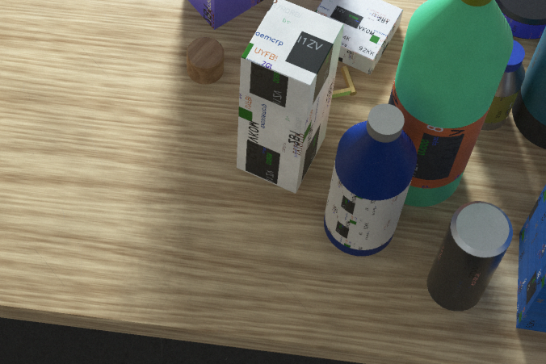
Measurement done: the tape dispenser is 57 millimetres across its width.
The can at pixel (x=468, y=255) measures 50 millimetres across.
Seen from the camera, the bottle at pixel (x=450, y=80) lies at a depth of 943 millimetres.
